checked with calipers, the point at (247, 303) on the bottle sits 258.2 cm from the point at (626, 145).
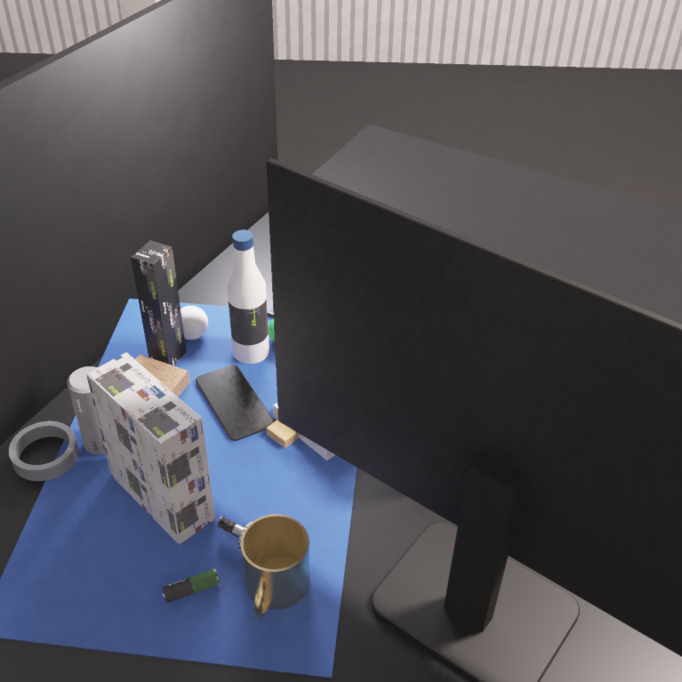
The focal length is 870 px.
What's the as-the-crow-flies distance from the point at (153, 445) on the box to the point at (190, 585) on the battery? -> 18.9 cm
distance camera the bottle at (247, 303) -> 132.7 cm
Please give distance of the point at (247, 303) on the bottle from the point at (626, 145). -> 258.2 cm
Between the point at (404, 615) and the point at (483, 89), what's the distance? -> 315.4 cm
